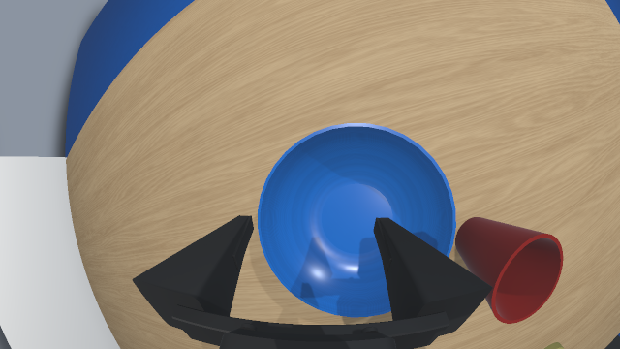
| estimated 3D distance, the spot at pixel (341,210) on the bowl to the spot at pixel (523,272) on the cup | 19.5 cm |
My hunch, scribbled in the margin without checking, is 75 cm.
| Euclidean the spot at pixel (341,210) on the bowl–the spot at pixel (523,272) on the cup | 19.5 cm |
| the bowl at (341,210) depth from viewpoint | 23 cm |
